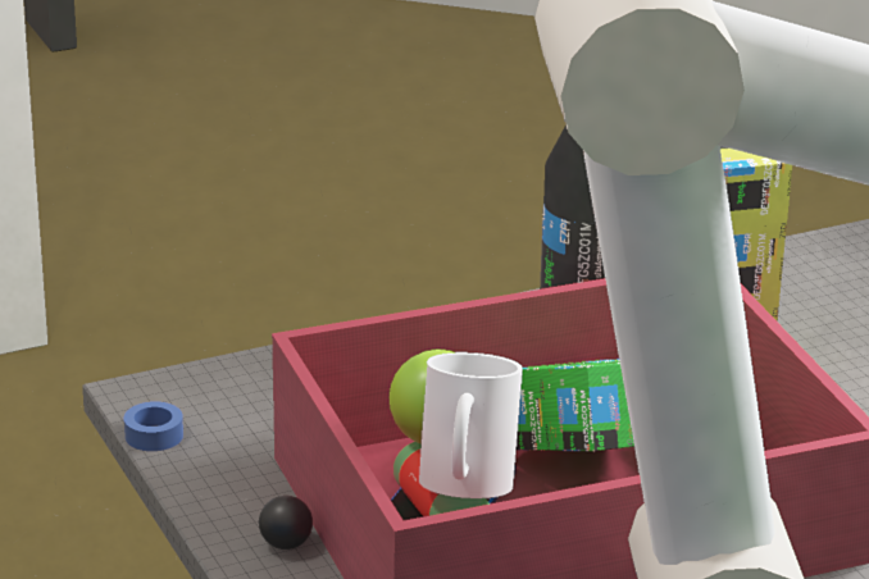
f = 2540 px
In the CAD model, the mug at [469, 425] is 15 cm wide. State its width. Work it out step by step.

True size ≈ 15.0 cm (given)
There's nothing to calculate: the width is 15.0 cm.
